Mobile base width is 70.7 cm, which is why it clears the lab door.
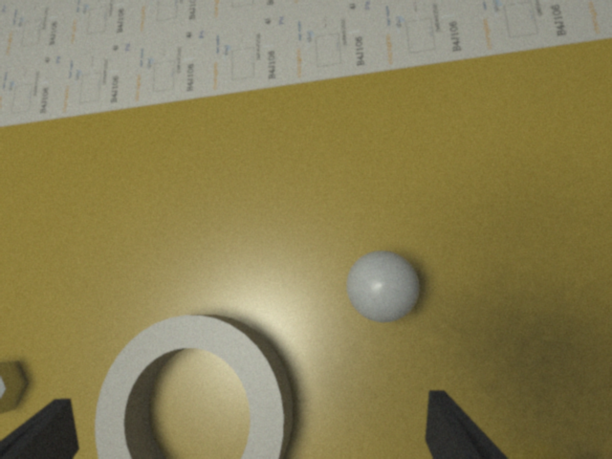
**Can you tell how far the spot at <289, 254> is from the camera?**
23.8 cm.

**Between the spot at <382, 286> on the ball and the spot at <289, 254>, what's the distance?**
7.4 cm.

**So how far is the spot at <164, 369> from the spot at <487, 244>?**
21.7 cm.

